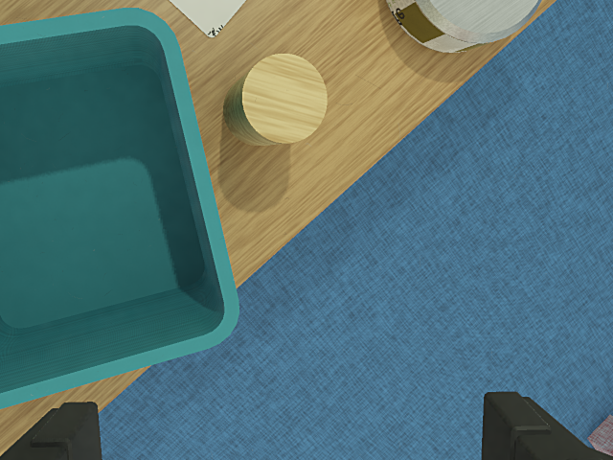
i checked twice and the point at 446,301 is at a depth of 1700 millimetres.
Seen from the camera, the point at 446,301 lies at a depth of 1700 millimetres.
